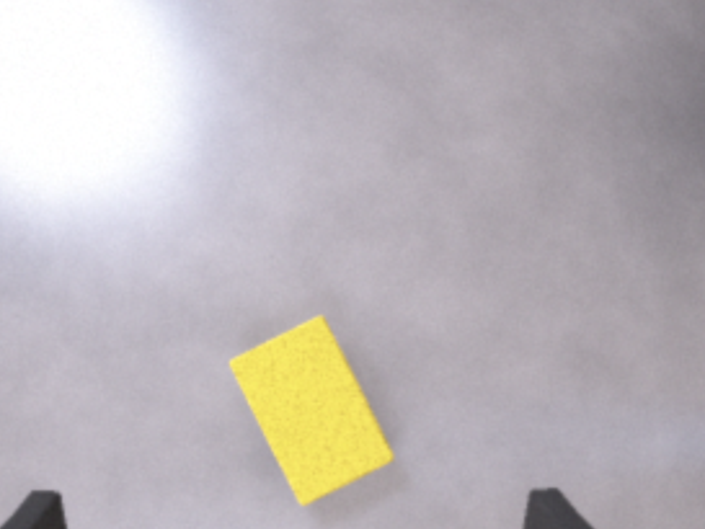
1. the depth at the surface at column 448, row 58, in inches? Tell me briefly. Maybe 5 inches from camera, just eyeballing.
Close to 18.9 inches.
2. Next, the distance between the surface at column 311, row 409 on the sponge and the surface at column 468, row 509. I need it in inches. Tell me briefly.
About 5.4 inches apart.
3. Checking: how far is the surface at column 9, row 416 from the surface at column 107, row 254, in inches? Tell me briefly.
roughly 5.7 inches
